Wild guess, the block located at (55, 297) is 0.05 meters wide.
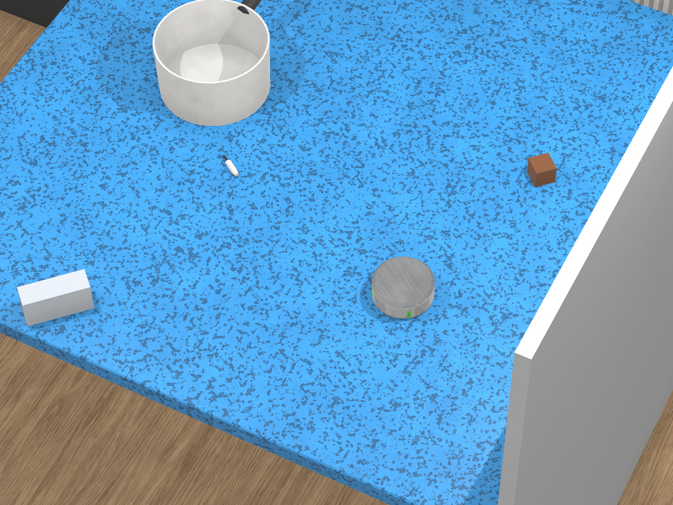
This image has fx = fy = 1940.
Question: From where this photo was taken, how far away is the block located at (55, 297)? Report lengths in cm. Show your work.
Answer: Physical size ≈ 5.6 cm
Edges: (50, 278), (61, 316)
Apparent size = √((61 − 50)² + (316 − 278)²) = 40 px
Depth = focal length × physical size ÷ apparent size = 1940 × 5.6 ÷ 40 = 271.6 cm
